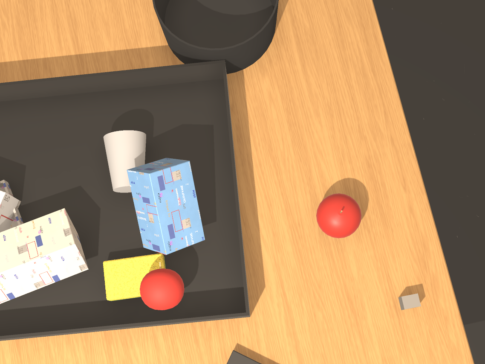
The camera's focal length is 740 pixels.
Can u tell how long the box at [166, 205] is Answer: 14 centimeters
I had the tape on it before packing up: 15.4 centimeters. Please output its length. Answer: 15.4 centimeters
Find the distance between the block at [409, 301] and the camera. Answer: 124.6 centimeters
